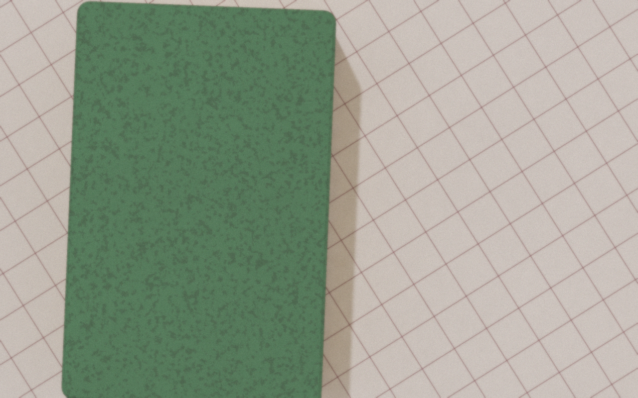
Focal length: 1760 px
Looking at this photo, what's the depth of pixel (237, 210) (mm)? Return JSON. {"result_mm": 497}
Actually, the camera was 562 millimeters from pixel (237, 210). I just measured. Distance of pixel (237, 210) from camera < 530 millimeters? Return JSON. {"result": false}
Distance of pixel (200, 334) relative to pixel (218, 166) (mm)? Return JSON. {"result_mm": 54}
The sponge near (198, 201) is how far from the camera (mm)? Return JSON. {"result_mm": 562}
